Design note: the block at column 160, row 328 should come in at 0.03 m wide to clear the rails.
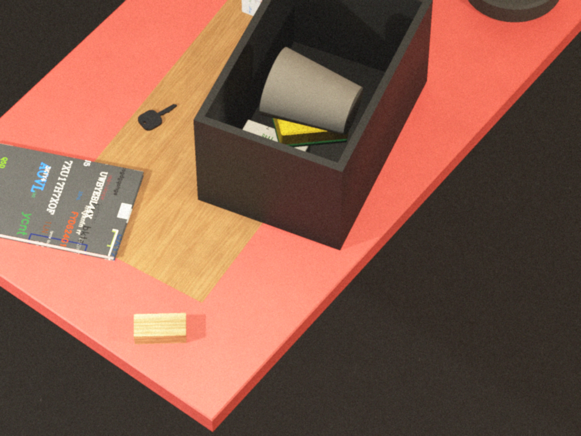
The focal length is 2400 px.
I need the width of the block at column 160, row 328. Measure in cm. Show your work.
Distance from the camera ≈ 297.6 cm
Opposite edges: (159, 314), (160, 343)
Apparent span = √((160 - 159)² + (343 - 314)²) = 29 px
Actual span = distance from the camera · apparent span / focal length = 297.6 · 29 / 2400 = 3.6 cm
